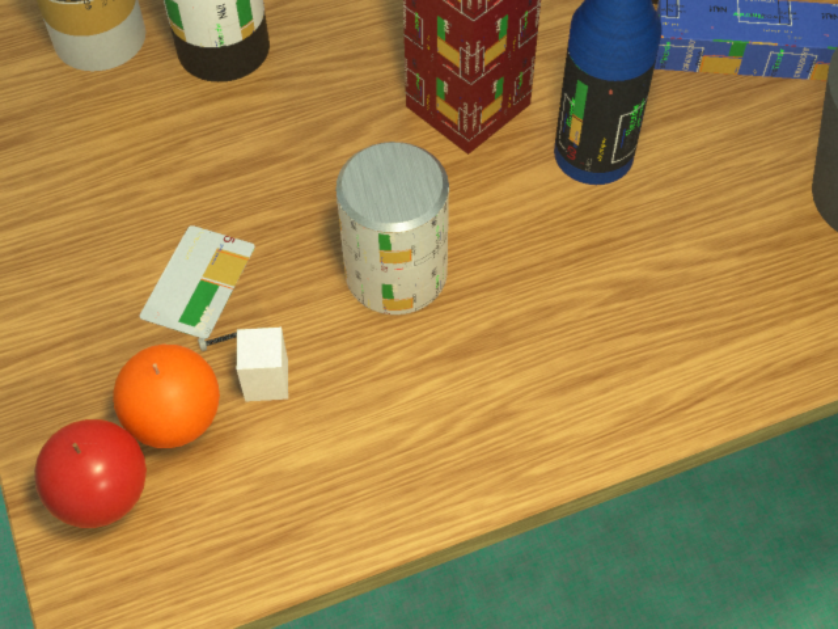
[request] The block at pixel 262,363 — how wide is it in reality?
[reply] Looks like 32 millimetres.
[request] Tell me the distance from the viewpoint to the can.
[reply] Close to 799 millimetres.
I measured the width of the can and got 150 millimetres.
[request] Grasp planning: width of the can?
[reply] 150 millimetres
